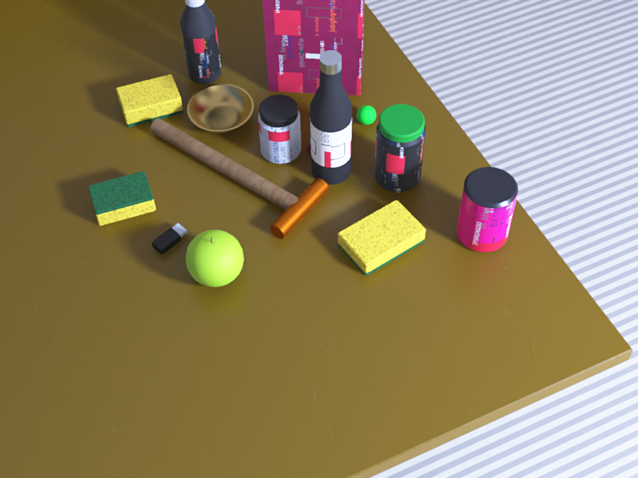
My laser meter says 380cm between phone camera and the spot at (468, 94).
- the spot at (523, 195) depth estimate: 350cm
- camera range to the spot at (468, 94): 380cm
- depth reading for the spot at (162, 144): 221cm
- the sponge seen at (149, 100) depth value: 223cm
